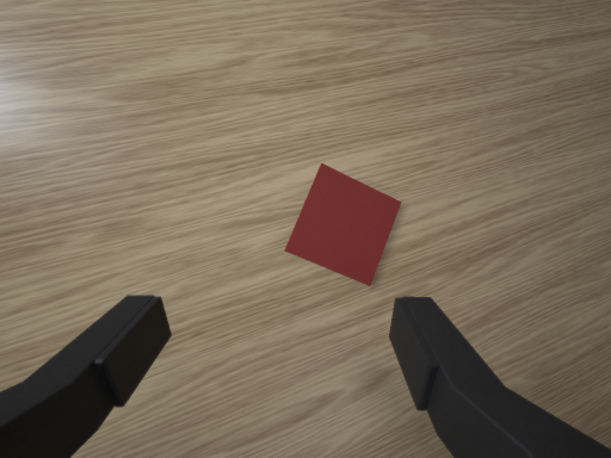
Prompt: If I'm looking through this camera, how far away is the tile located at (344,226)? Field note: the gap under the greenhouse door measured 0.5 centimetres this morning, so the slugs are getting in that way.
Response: 16.6 centimetres.

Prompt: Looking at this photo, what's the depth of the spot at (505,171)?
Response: Roughly 19.8 centimetres from the viewpoint.

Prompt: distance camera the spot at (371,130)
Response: Around 17.6 centimetres.

